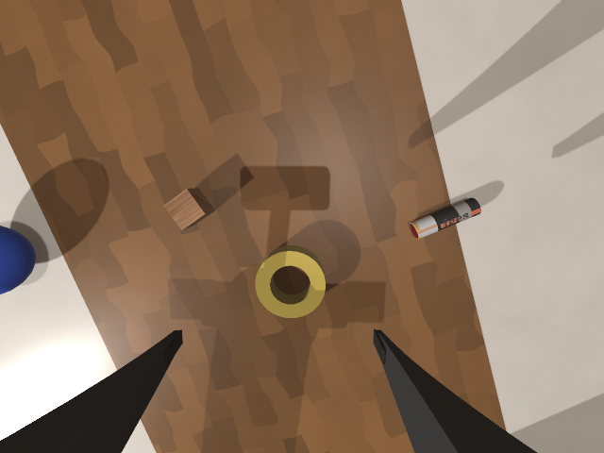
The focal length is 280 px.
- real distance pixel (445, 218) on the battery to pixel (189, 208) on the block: 19 centimeters
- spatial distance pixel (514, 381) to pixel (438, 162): 21 centimeters
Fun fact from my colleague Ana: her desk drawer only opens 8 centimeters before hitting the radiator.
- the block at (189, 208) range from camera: 21 centimeters
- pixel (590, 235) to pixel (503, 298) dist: 8 centimeters
